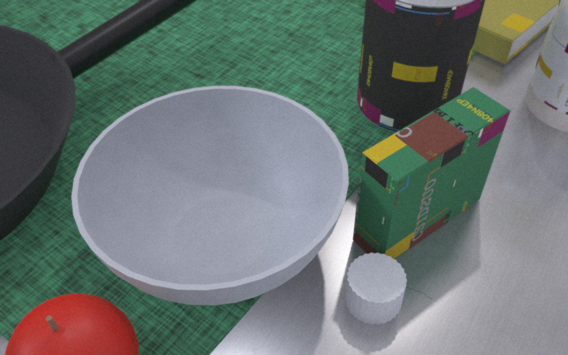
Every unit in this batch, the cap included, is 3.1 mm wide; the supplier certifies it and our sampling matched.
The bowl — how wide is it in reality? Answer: 14.4 centimeters.
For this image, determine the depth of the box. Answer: 30.8 centimeters.
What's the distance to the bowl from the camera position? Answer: 38.3 centimeters.
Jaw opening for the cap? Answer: Roughly 3.1 centimeters. The 3.1 mm figure must have the wrong number or unit.
